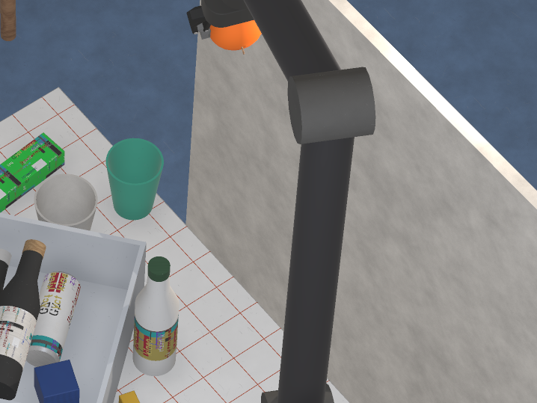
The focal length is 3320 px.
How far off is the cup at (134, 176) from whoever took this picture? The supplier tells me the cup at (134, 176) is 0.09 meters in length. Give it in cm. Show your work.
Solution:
Real size = 9.0 cm (your figure)
Edges: (134, 138), (134, 219)
Apparent size = 219 - 138 = 81 px
Distance = focal length · real size / apparent size = 3320 · 9.0 / 81 = 368.9 cm
